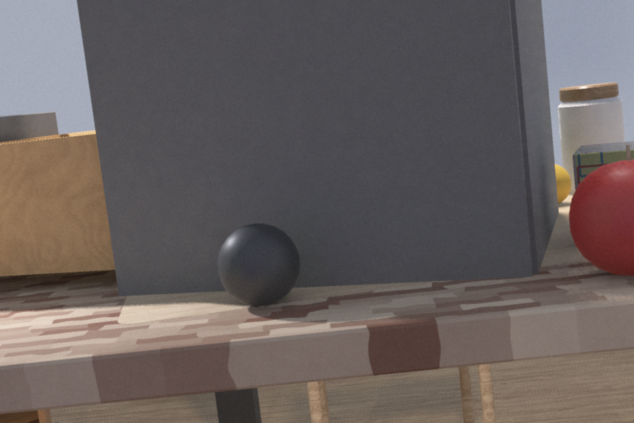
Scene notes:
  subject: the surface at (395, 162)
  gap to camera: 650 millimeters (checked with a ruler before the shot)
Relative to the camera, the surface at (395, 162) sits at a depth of 650 millimeters.
